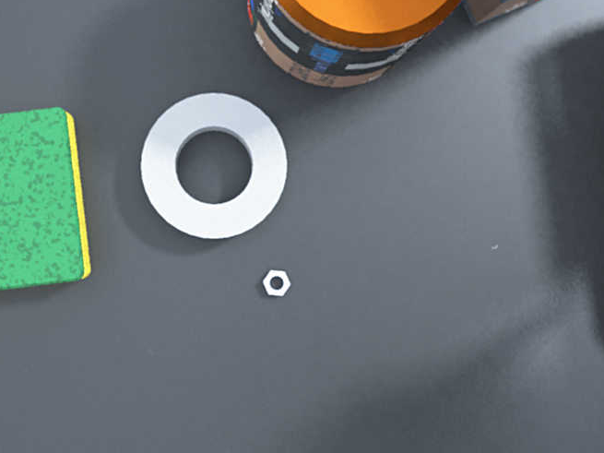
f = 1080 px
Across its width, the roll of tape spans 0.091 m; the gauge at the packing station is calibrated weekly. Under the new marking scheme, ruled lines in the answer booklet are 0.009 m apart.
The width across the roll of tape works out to 0.091 m.
